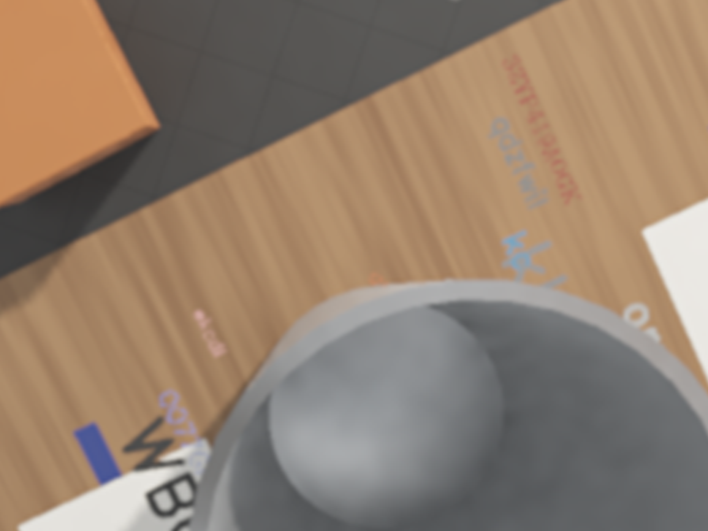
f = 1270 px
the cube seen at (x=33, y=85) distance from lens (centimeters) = 26.1
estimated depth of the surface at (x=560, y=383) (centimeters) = 26.5
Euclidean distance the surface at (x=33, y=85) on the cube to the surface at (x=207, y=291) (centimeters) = 7
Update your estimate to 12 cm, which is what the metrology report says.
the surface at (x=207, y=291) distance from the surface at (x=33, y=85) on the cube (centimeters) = 12
